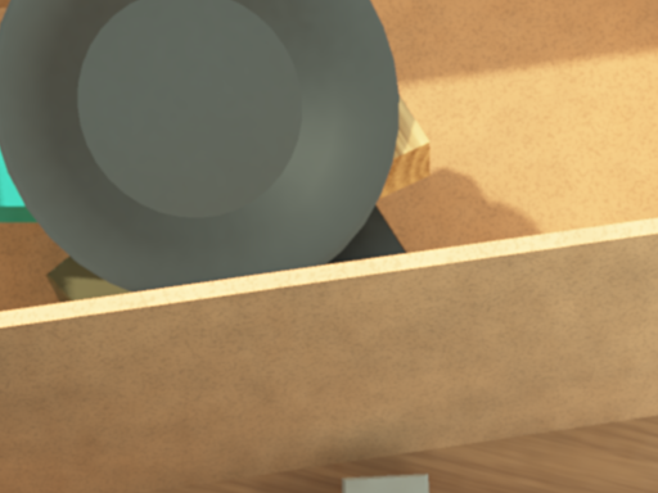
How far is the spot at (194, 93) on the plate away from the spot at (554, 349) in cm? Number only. 17.2
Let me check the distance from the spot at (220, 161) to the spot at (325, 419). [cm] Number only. 11.4
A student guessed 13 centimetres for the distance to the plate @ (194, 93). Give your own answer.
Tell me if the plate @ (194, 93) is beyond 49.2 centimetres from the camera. yes
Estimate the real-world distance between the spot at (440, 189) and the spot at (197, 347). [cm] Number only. 23.8
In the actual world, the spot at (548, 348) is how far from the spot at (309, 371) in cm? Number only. 9.2
